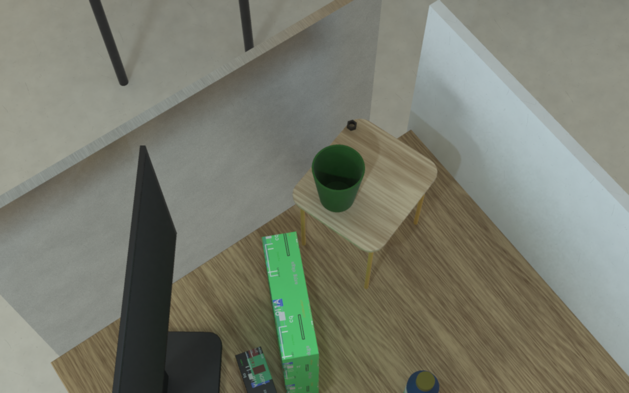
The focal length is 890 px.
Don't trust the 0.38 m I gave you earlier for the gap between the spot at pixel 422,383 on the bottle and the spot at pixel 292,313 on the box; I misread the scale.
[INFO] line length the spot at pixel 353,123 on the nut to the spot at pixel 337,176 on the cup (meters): 0.12
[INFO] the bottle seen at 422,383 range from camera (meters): 1.44
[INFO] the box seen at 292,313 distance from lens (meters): 1.33
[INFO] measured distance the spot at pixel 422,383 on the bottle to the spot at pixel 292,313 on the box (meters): 0.27
